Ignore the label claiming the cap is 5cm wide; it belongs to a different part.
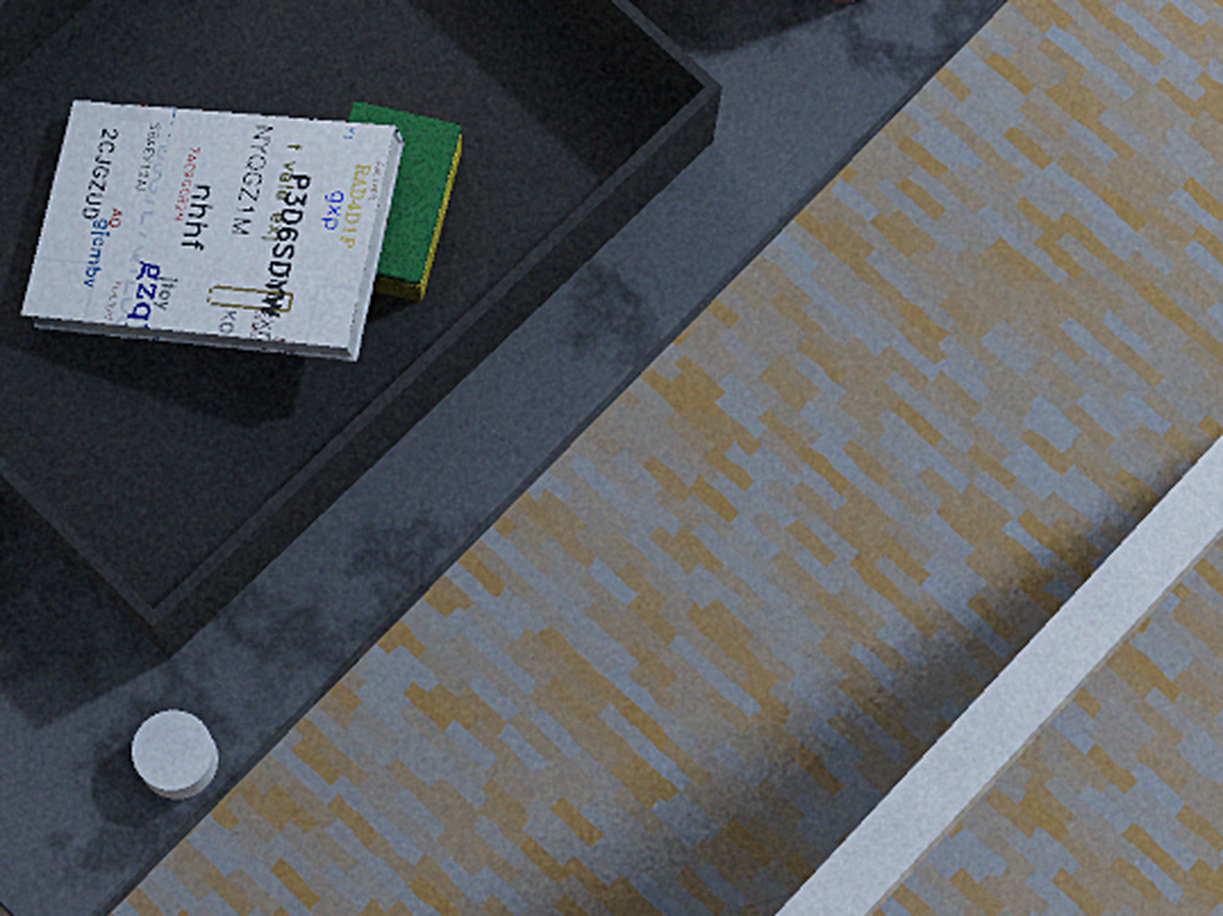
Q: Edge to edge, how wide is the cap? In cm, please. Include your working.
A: Distance ~ 151.7 cm
Edge pixels: (139, 772), (210, 736)
Span in pixels = sqrt((210 - 139)**2 + (772 - 736)**2) = 80 px
Focal length ~ 3040 px
Actual span = distance * span in pixels / focal length = 151.7 * 80 / 3040 = 4.0 cm
